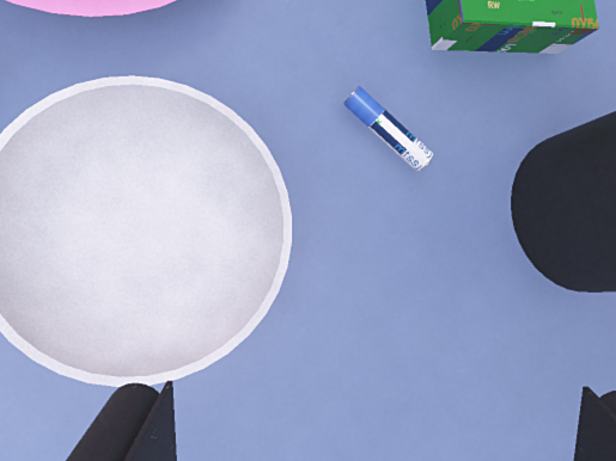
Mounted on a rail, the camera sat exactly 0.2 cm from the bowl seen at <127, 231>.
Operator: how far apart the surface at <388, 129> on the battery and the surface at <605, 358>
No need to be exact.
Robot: Straight line: 0.15 m.
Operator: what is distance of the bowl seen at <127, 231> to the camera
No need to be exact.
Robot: It looks closer to 0.2 m, so I'd double-check that 0.2 cm.
